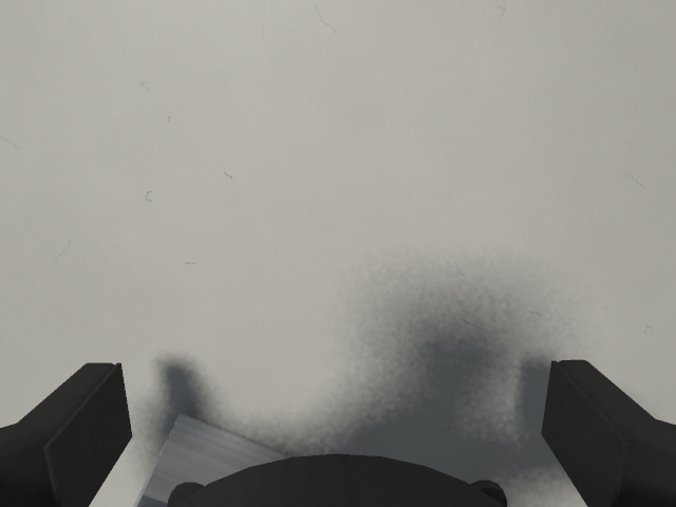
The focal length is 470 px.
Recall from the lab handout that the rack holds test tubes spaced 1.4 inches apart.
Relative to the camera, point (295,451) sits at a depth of 6 inches.
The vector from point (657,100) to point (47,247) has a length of 6 inches.
